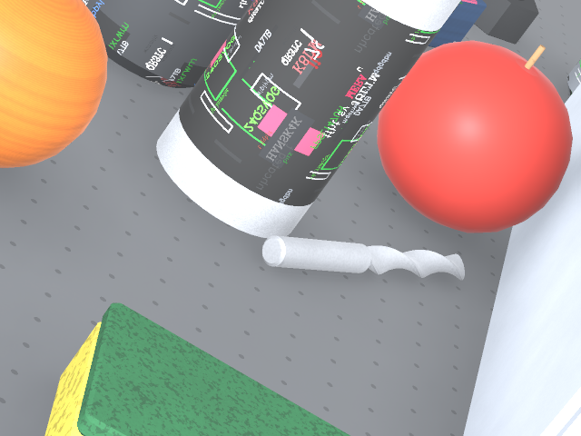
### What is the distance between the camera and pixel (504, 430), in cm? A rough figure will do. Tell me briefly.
Estimated at 64 centimeters.

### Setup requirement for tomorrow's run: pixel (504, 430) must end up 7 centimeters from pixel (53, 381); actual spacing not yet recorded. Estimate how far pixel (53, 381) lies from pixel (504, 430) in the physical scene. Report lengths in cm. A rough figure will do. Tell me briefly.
My estimate is 15 centimeters.

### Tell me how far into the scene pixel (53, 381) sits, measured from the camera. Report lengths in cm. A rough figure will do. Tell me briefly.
Approximately 57 centimeters.

